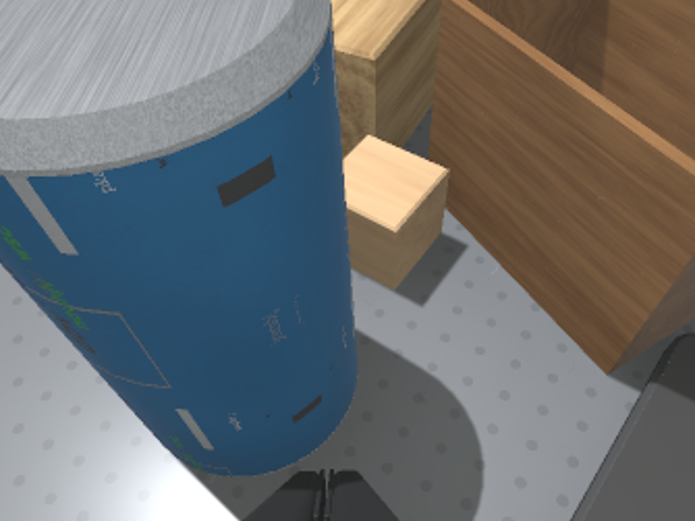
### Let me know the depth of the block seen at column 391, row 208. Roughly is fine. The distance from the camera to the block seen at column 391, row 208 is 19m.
19m can't be right. It looks like about 0.18m.

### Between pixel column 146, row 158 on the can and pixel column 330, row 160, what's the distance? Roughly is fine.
0.04m

